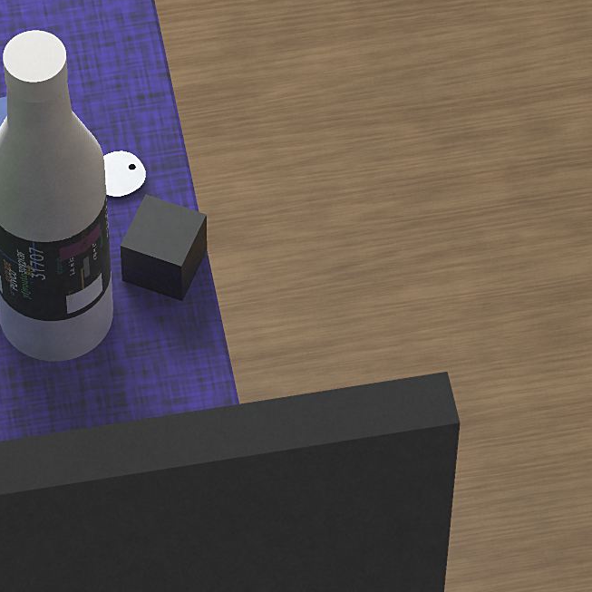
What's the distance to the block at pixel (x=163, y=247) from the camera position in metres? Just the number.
1.94
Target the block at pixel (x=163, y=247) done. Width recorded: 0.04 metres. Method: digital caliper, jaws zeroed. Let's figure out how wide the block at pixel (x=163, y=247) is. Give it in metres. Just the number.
0.04
